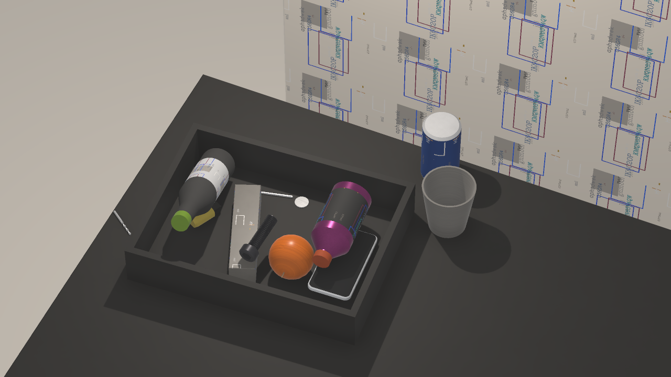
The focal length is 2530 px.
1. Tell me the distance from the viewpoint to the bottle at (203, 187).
4.17 m.
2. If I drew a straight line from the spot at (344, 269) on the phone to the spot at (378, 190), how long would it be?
0.17 m.
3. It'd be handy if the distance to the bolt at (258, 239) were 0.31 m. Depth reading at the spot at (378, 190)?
4.25 m.
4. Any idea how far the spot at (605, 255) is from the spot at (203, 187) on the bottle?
0.68 m.
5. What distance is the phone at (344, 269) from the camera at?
4.17 m.
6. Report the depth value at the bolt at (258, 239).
4.15 m.
